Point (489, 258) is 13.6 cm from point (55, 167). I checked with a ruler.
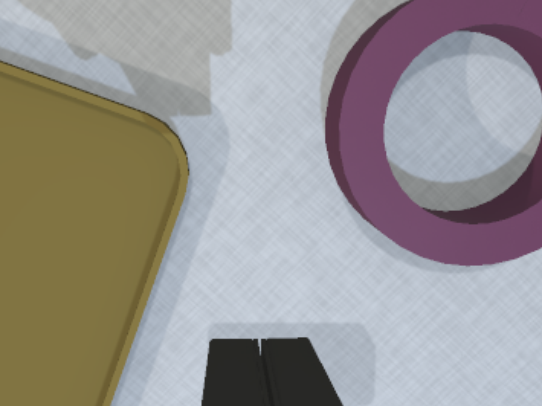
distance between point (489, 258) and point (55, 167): 13.6 cm
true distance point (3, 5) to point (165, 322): 11.4 cm
